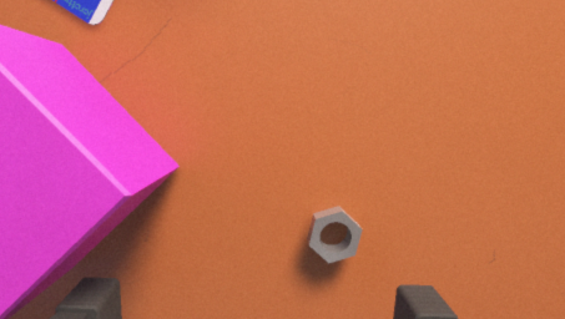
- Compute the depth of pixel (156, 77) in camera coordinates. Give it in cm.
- 11.7cm
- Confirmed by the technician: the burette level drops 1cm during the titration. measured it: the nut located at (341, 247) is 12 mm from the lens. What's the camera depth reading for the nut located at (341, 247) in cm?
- Roughly 11.9cm. The 12 mm figure must have the wrong number or unit.
